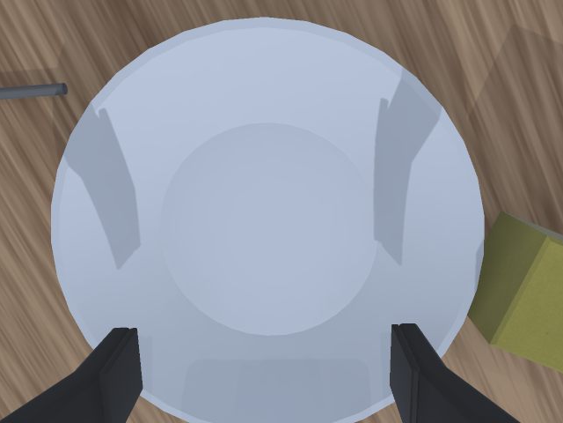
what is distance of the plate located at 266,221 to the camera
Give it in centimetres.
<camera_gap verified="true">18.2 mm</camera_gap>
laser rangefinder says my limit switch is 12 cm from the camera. Roughly 18.2 cm. The 18.2 mm figure must have the wrong number or unit.
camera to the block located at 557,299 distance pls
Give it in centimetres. 14.7 cm
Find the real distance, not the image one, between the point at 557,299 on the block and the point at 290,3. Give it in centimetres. 13 cm
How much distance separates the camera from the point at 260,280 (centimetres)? 18.7 cm
